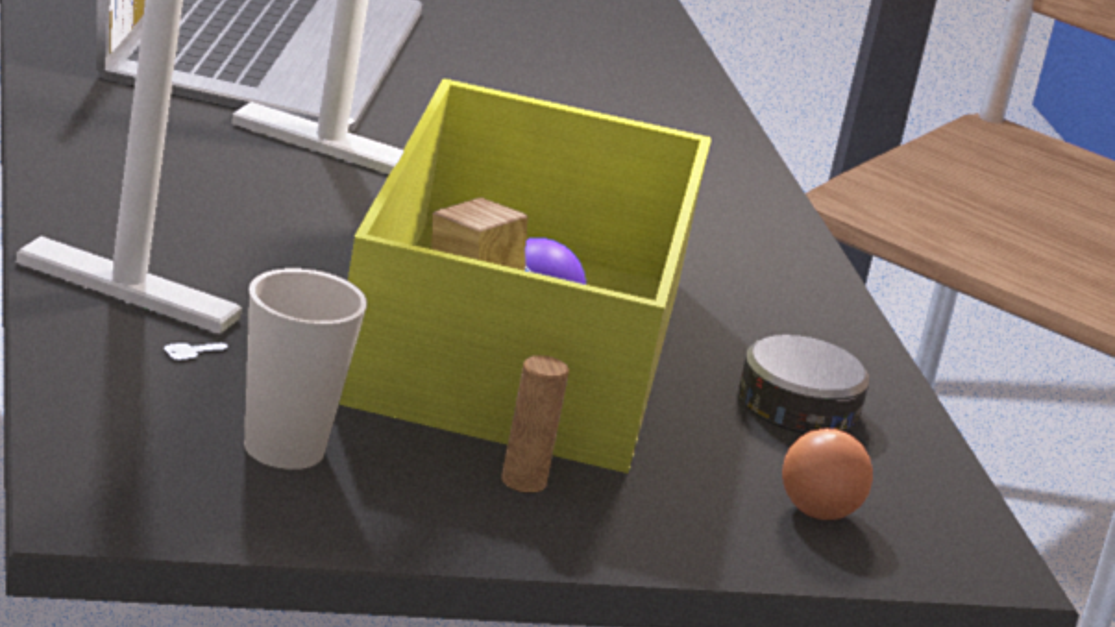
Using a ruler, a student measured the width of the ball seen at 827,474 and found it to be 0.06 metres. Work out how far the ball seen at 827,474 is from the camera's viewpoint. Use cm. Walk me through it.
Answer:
Real span = 6.0 cm (given)
Endpoints: (783, 474), (871, 474)
Span in the image = 871 - 783 = 88 px
Focal length ≈ 2680 px
Distance = focal length * real span / span in the image = 2680 * 6.0 / 88 = 182.7 cm
